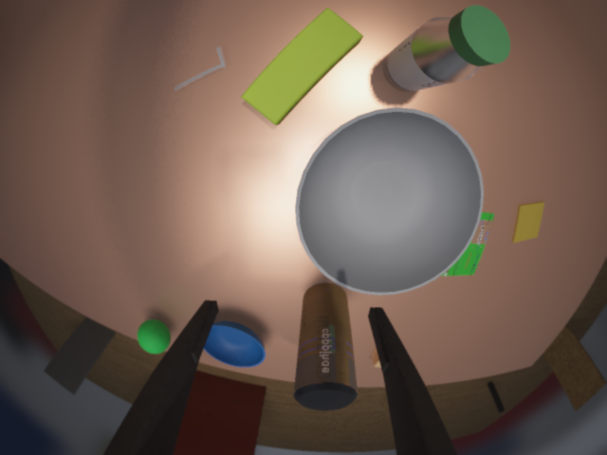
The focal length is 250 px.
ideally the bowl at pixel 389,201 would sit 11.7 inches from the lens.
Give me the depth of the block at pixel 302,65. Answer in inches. ~6.4 inches
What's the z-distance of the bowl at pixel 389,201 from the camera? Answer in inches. ~8.9 inches
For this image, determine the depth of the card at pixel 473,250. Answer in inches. ~9.7 inches
